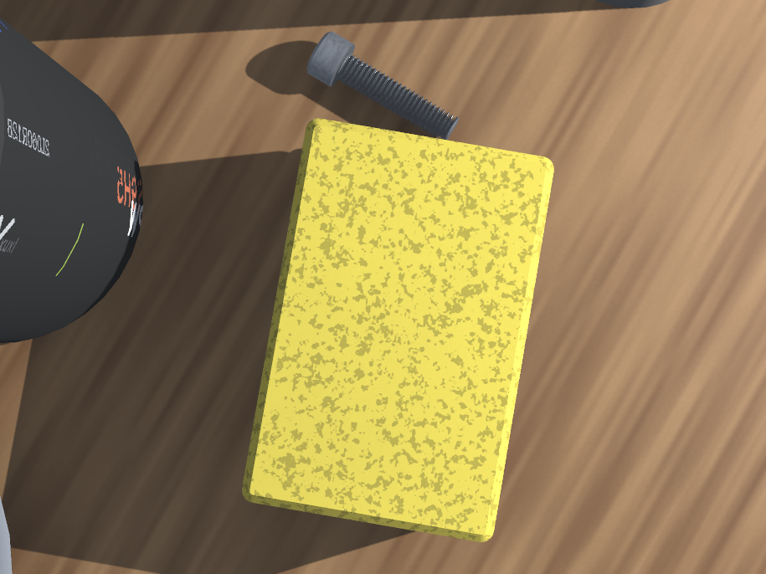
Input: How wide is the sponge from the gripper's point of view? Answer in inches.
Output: My estimate is 2.2 in.
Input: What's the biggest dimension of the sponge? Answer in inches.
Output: That's around 3.4 in.
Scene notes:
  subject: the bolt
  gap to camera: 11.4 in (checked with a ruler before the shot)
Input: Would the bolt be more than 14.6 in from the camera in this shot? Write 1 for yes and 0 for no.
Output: 0
